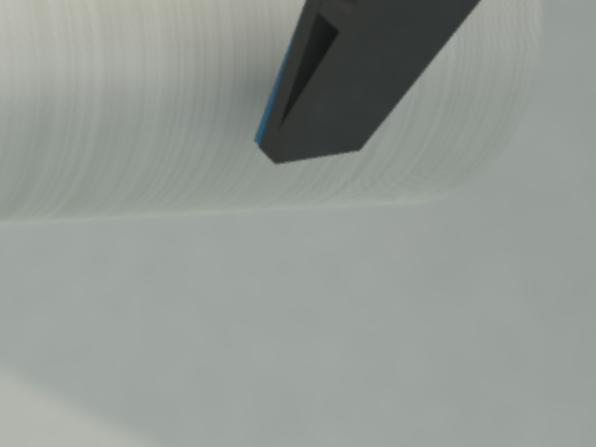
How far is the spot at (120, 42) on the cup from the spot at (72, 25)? 0.8 cm.
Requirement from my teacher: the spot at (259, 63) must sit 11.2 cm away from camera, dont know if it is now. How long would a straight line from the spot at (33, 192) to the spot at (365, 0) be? 5.5 cm.
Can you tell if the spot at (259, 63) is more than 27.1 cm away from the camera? No.
